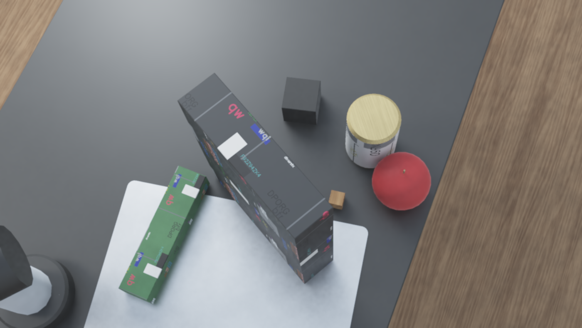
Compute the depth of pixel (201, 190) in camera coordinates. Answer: around 104.3 cm
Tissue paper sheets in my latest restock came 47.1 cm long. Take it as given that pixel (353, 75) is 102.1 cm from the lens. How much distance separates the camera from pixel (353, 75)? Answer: 102.1 cm
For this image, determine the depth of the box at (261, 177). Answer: around 70.6 cm
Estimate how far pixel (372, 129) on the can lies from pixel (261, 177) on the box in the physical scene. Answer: around 22.7 cm
